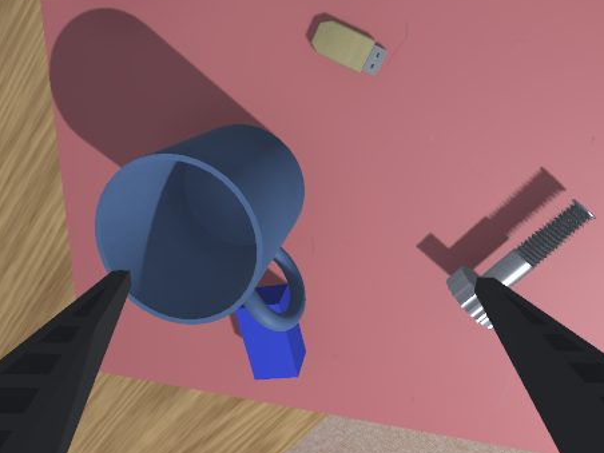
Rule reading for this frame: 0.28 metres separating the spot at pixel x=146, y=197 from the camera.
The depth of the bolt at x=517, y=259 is 0.285 metres.
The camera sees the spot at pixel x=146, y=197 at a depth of 0.28 metres.
